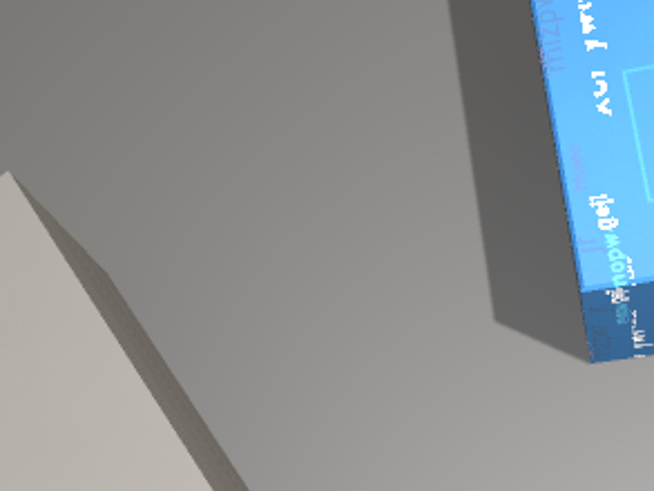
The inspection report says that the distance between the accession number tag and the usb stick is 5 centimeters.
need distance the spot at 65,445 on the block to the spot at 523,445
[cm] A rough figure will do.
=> 11
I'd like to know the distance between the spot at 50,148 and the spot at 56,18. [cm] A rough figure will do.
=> 4
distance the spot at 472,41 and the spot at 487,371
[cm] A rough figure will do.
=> 9
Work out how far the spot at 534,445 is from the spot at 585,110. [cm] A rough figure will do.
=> 8
